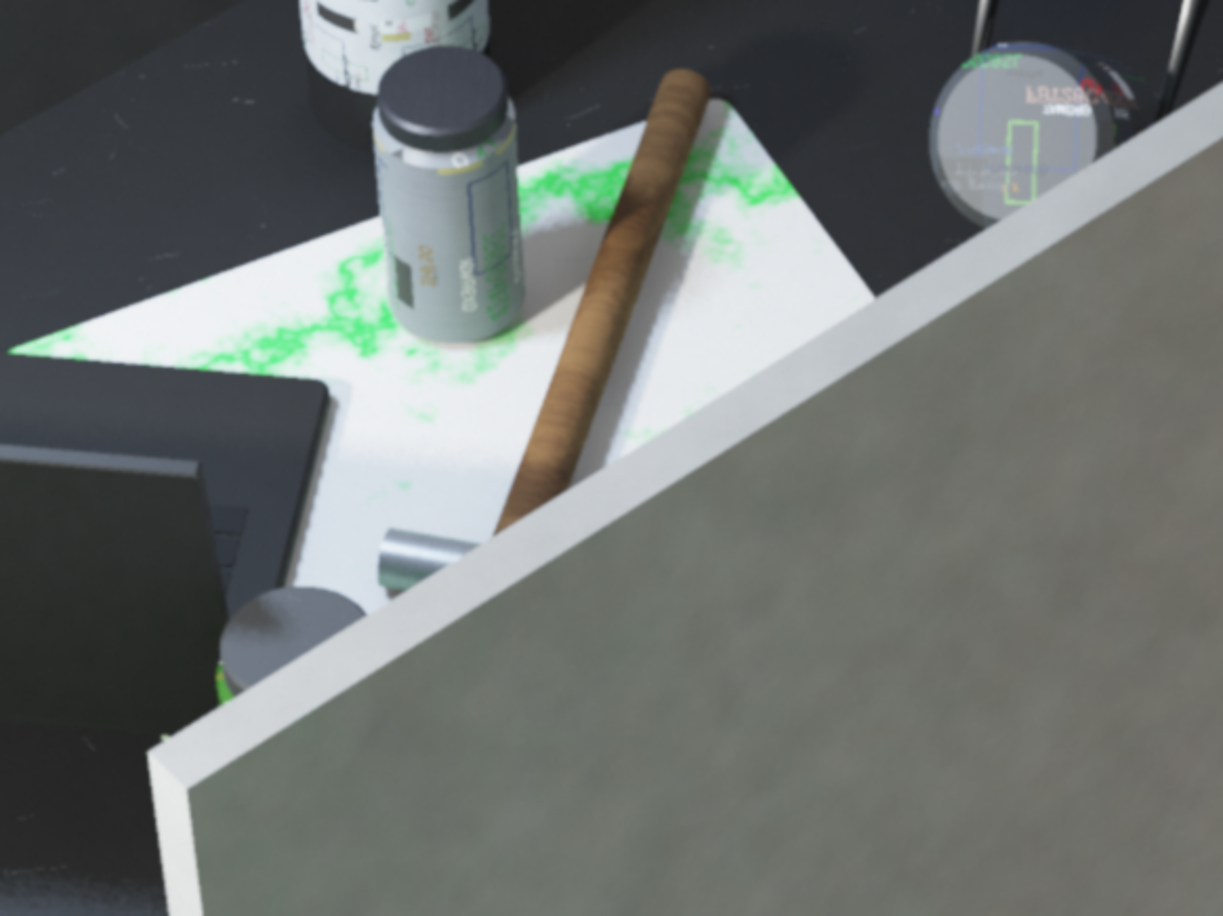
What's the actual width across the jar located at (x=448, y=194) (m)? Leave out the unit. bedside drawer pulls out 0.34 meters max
0.06
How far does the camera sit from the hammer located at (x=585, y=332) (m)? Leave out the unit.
2.56
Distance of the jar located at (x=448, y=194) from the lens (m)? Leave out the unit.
2.52
